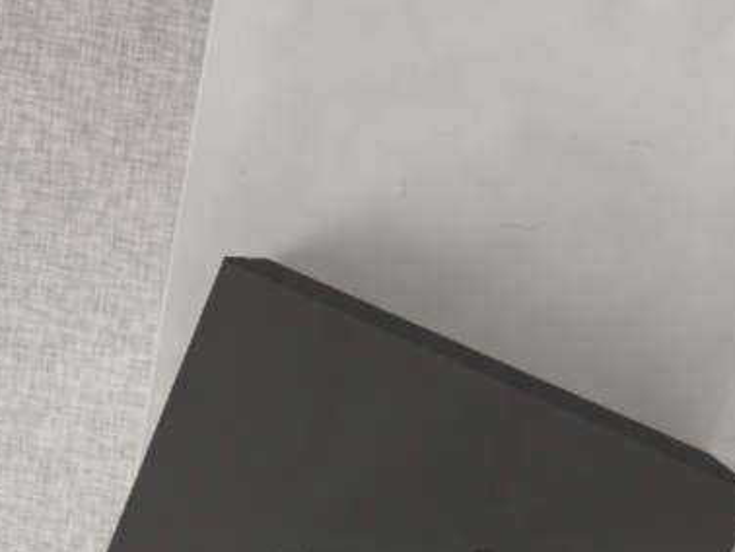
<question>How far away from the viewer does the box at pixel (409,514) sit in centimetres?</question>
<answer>15.7 cm</answer>
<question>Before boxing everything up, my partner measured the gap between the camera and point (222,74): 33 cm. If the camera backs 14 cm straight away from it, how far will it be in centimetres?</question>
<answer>47 cm</answer>
